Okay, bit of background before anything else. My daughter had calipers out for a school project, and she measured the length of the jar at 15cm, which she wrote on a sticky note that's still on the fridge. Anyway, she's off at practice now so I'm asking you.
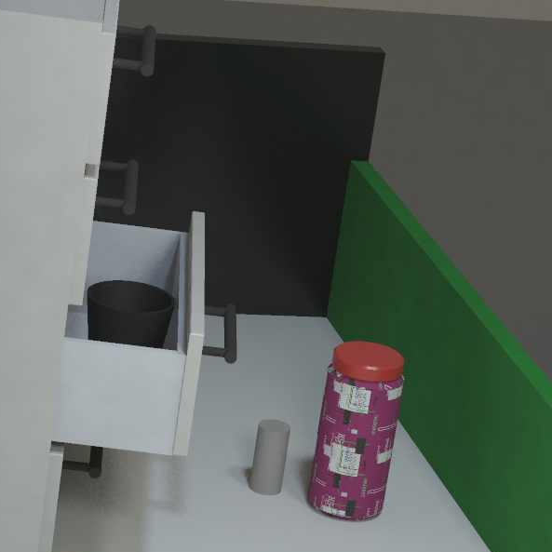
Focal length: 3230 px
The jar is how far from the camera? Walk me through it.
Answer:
Physical size = 15.0 cm (as stated)
Edges: (341, 519), (371, 343)
Apparent size = sqrt((371 - 341)^2 + (519 - 343)^2) = 179 px
Distance from the camera = focal length * physical size / apparent size = 3230 * 15.0 / 179 = 270.7 cm
